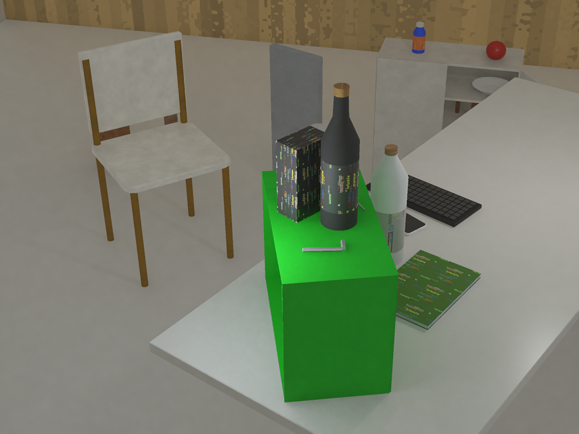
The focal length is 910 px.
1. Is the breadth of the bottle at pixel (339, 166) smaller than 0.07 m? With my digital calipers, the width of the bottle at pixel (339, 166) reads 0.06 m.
Yep
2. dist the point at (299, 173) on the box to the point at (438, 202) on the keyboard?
0.62 m
